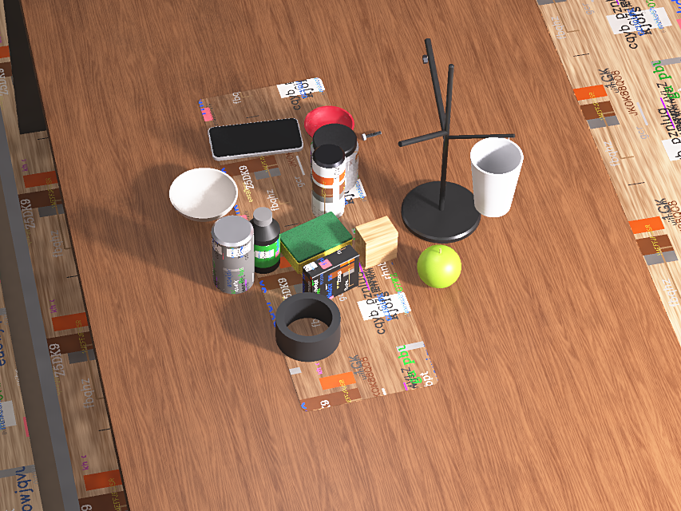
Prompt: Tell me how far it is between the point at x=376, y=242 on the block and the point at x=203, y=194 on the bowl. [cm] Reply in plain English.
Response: Straight-line distance, the point at x=376, y=242 on the block to the point at x=203, y=194 on the bowl: 32 centimetres.

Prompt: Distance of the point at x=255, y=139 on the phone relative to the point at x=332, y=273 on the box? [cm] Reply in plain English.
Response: The direct distance between the point at x=332, y=273 on the box and the point at x=255, y=139 on the phone works out to 37 centimetres.

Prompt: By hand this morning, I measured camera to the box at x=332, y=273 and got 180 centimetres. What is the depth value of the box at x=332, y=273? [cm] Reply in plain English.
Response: The camera depth at the box at x=332, y=273 is 180 centimetres.

